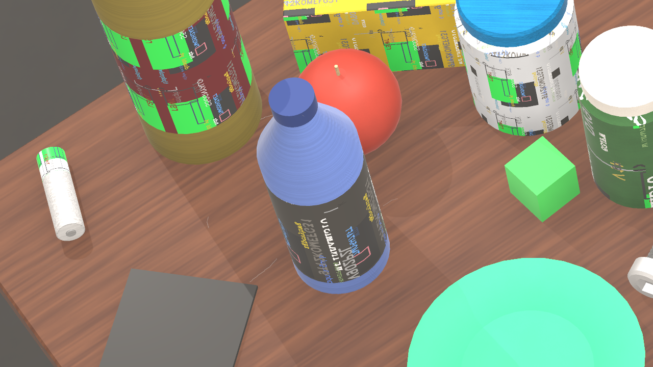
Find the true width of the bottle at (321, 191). 0.07 m
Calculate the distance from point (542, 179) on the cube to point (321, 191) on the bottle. 0.17 m
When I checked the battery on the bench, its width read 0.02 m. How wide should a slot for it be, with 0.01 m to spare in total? 0.03 m
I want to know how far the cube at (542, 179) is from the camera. 1.92 m
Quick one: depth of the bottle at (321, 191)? 1.83 m
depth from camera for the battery 2 m
